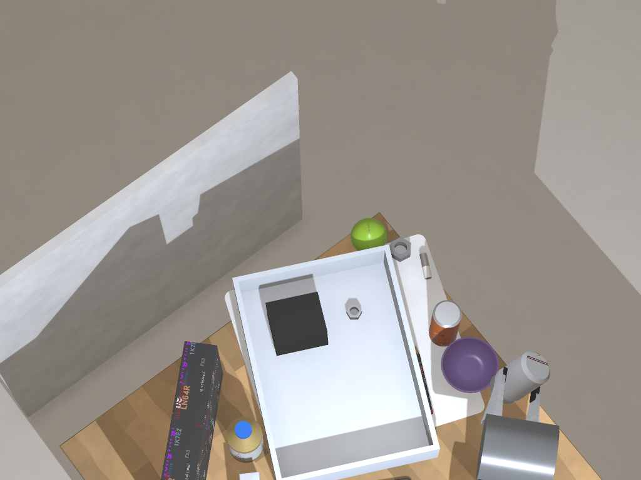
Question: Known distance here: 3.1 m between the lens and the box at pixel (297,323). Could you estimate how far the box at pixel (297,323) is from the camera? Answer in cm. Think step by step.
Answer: Depth ≈ 310.0 cm (as stated)
So the depth is 310.0 cm.
